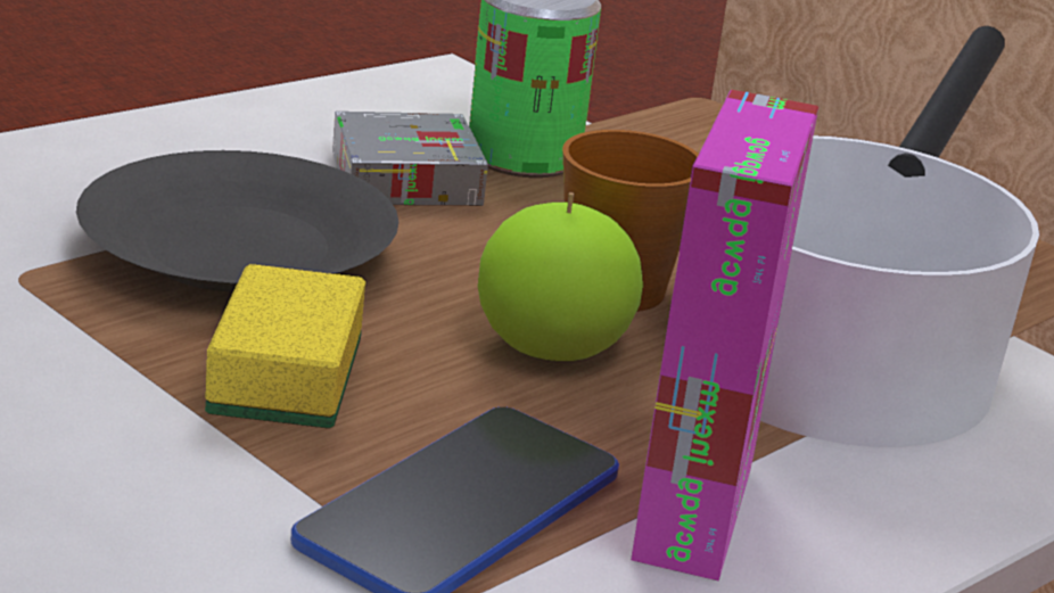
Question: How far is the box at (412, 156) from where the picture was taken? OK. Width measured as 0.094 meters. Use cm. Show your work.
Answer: Physical size: about 9.4 cm (from the question)
Edge pixels: (334, 157), (485, 160)
Apparent size = sqrt((485 - 334)^2 + (160 - 157)^2) = 151 px
Focal length: about 1820 px
Distance from the camera = focal length * physical size / apparent size = 1820 * 9.4 / 151 = 113.3 cm
